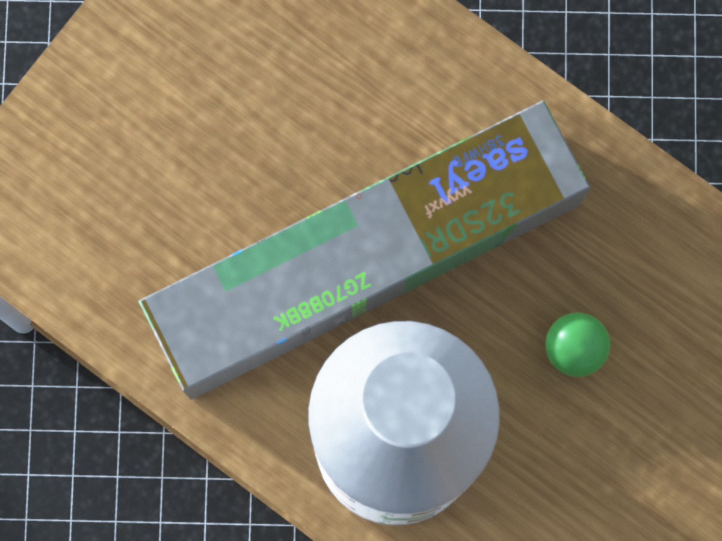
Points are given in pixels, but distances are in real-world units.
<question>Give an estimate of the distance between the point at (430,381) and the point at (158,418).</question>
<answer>53.2 cm.</answer>
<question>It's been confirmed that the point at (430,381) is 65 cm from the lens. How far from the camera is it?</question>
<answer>65 cm.</answer>
